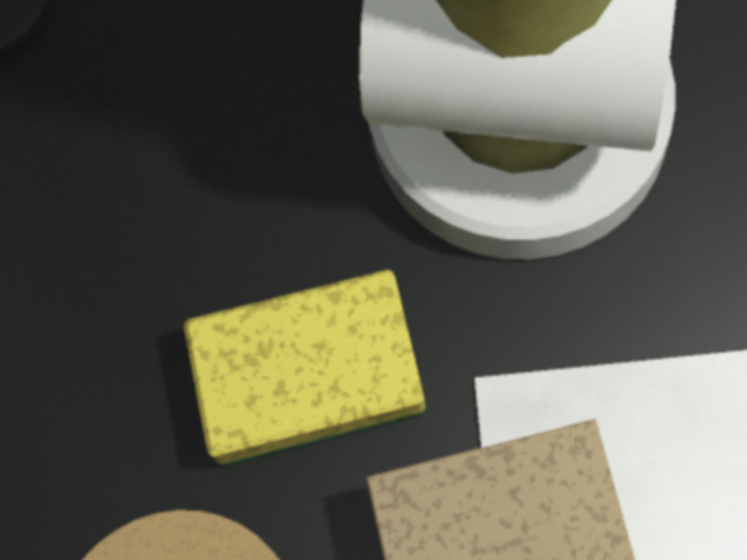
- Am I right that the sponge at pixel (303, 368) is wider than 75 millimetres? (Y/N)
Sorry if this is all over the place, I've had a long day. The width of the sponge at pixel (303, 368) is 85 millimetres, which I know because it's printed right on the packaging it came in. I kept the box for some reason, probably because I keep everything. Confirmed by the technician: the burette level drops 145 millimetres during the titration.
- Y
